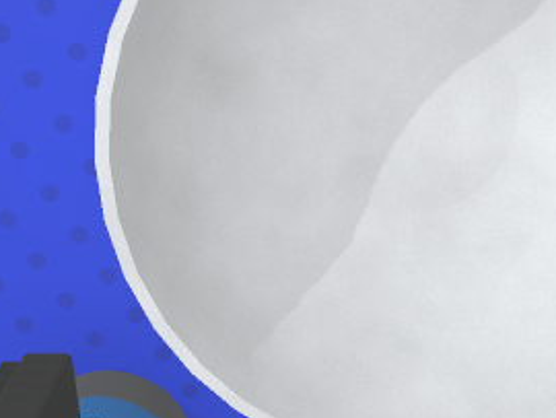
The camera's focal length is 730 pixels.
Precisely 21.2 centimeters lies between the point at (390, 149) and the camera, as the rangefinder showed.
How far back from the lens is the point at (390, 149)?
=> 21.2 centimeters.
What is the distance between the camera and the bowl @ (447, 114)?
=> 20.9 centimeters.
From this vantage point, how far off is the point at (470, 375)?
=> 20 centimeters.
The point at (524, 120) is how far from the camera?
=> 20.9 centimeters.
